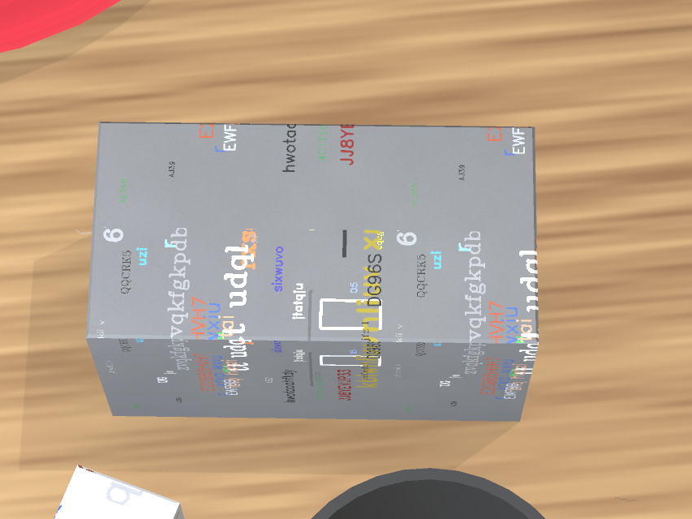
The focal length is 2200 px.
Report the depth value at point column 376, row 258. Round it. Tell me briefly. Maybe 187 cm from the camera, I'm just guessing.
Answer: 60 cm or so.
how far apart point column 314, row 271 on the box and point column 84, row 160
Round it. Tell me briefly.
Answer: Close to 12 cm.
